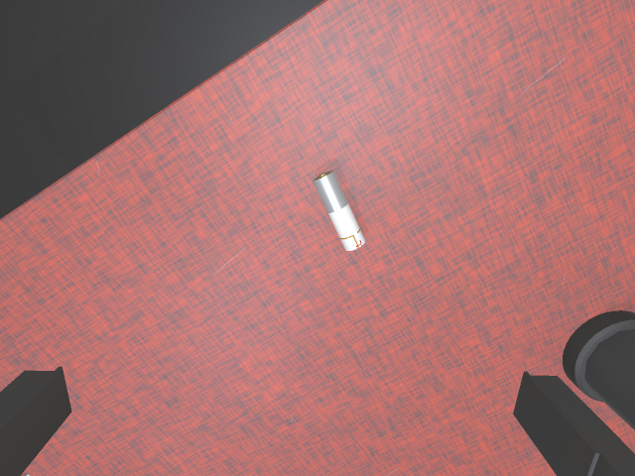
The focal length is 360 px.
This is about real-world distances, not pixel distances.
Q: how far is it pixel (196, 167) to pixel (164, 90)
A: Approx. 1027 millimetres.
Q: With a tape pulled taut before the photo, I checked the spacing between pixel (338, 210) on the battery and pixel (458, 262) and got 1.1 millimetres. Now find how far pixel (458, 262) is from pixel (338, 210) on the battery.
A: About 122 millimetres, going by the photo. Is 1.1 millimetres a typo?
